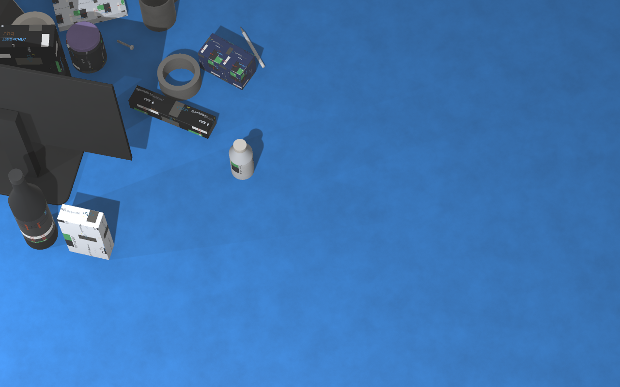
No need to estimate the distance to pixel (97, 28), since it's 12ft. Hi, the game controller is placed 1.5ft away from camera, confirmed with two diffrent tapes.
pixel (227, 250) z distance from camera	12ft
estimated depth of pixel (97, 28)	12ft
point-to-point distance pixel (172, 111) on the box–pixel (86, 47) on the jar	1ft
